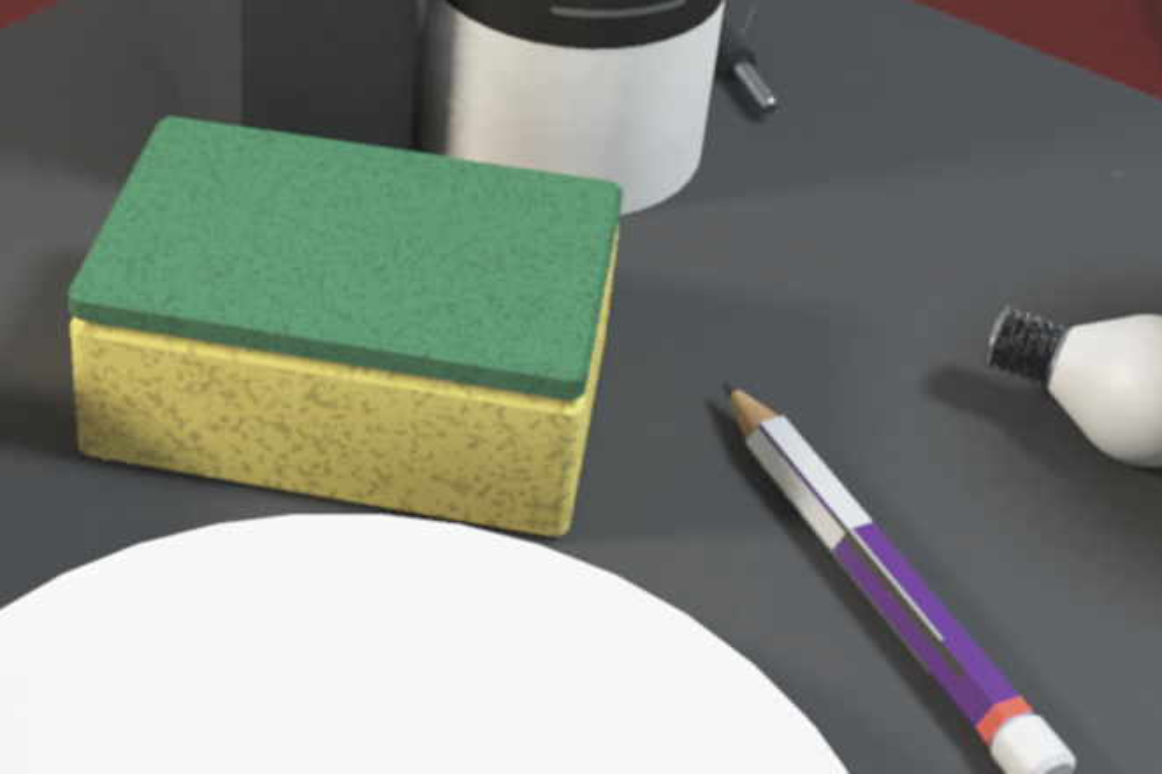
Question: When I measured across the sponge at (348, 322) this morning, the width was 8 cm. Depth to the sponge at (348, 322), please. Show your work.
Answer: Physical span: about 8.0 cm, as given
Edge pixels: (79, 270), (599, 361)
Span in pixels = sqrt((599 - 79)^2 + (361 - 270)^2) = 528 px
Focal length: about 2070 px
Depth = focal length * physical span / span in pixels = 2070 * 8.0 / 528 = 31.4 cm
